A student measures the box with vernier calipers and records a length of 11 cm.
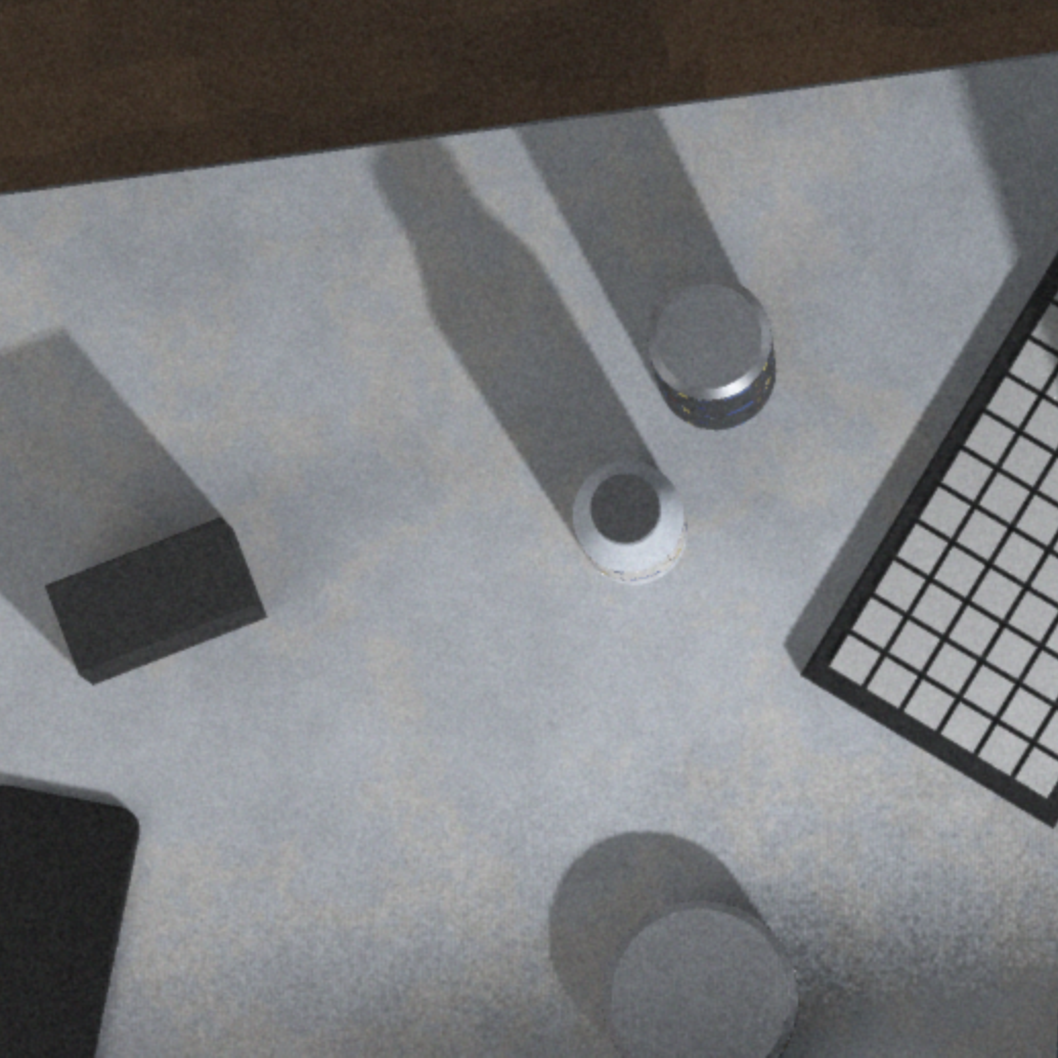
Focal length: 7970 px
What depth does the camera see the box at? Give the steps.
Physical size = 11.0 cm (given)
Edges: (63, 637), (247, 566)
Size in the image = √((247 - 63)² + (637 - 566)²) = 197 px
Distance = focal length · physical size / size in the image = 7970 · 11.0 / 197 = 445.0 cm
